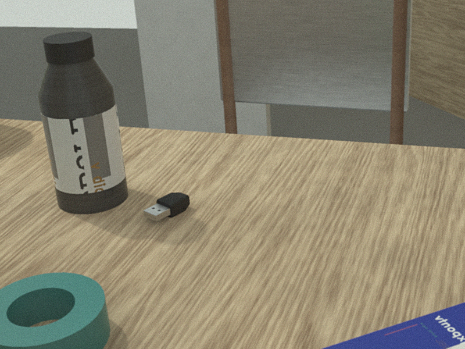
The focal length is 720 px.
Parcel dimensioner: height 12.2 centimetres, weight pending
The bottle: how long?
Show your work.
Depth ≈ 45.9 cm
Edges: (65, 33), (97, 212)
Apparent size = sqrt((97 - 65)^2 + (212 - 33)^2) = 182 px
True size = depth * apparent size / focal length = 45.9 * 182 / 720 = 11.6 cm
